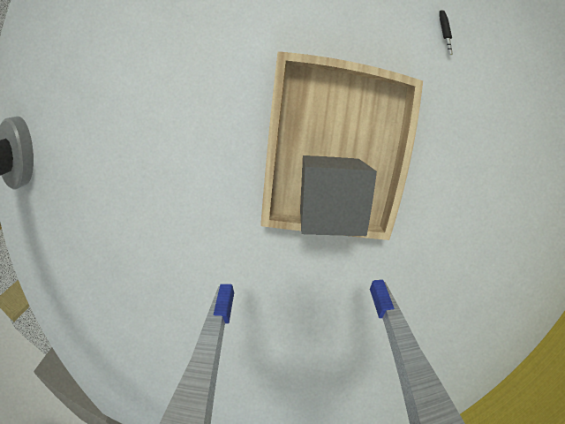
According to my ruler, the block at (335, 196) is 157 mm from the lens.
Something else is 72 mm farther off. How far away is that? 229 mm
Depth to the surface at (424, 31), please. Approx. 147 mm
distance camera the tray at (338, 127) Approx. 184 mm
